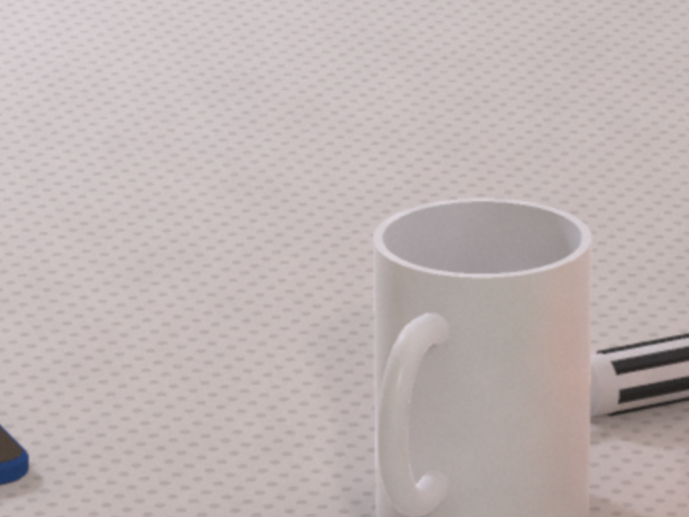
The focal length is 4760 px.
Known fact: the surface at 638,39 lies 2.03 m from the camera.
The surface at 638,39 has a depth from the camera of 2.03 m.
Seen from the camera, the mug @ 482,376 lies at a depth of 1.53 m.
